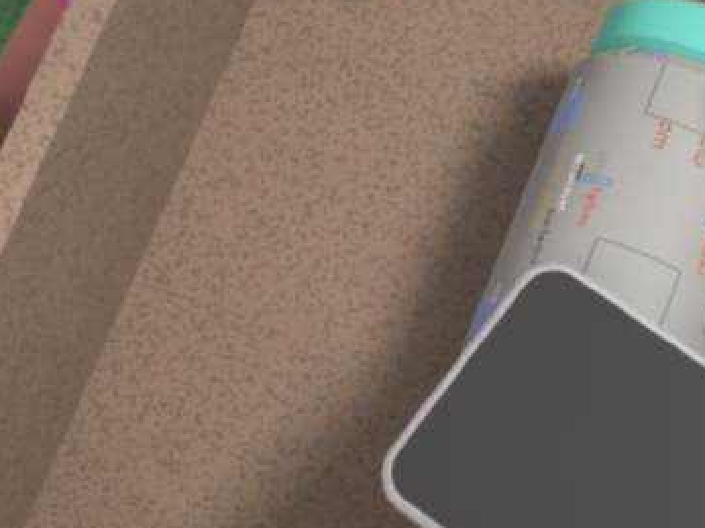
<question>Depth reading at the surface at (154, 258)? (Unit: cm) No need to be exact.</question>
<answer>~50 centimetres</answer>
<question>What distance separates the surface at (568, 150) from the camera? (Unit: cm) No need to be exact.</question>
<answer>~45 centimetres</answer>
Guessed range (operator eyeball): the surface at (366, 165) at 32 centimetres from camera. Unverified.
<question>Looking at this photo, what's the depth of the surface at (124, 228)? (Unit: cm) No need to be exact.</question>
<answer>~48 centimetres</answer>
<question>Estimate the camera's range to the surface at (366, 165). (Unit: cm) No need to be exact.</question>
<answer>~51 centimetres</answer>
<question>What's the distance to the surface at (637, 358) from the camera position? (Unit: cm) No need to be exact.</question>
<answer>~42 centimetres</answer>
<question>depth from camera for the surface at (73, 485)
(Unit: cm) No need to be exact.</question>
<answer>~49 centimetres</answer>
